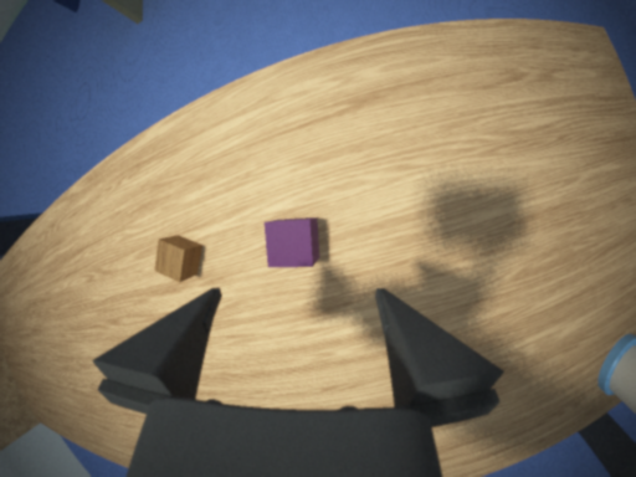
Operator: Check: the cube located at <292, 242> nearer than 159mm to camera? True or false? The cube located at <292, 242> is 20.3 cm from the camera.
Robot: false
